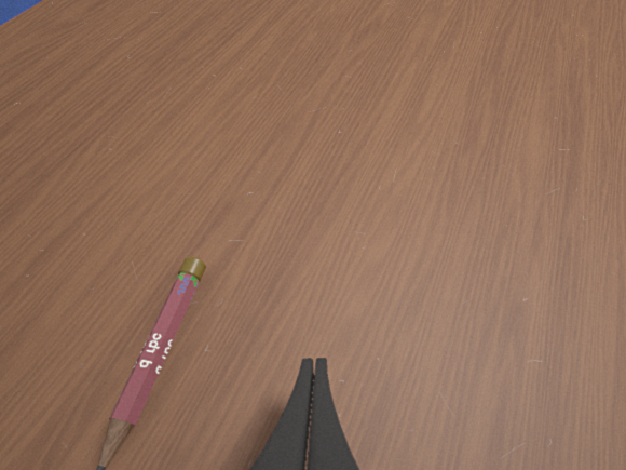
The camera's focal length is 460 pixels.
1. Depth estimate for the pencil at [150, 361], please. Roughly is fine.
approx. 0.19 m
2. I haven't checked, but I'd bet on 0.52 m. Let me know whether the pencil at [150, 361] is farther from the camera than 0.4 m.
no
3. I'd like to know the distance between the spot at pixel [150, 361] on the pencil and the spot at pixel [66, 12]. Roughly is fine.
approx. 0.29 m
